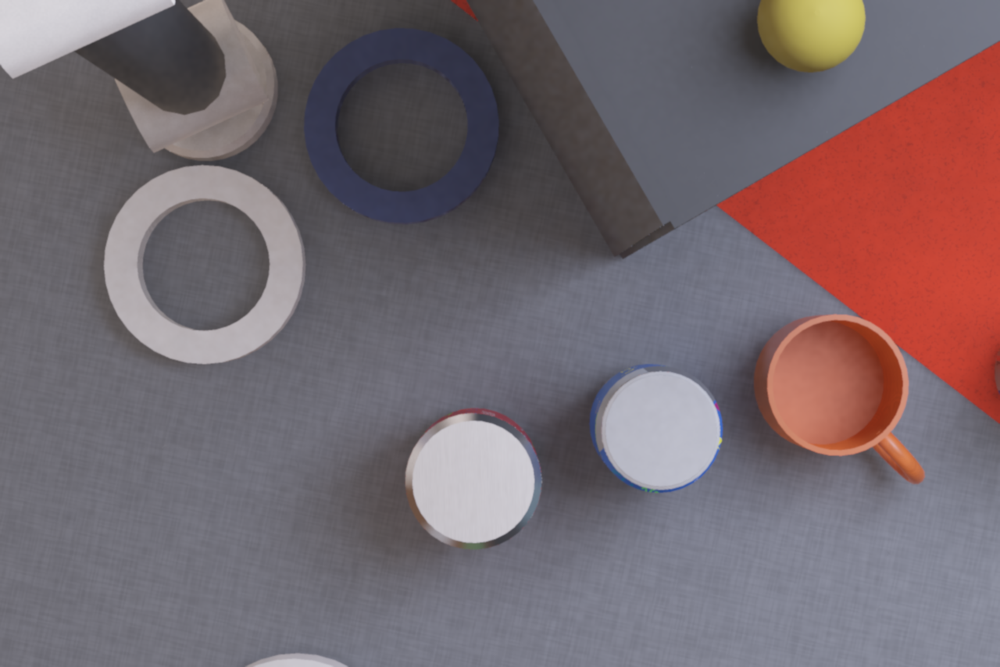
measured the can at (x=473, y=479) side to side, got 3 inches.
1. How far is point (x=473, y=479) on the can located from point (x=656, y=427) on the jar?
4.1 inches
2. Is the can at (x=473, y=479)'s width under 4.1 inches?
yes
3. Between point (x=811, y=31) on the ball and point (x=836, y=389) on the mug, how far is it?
21.6 inches
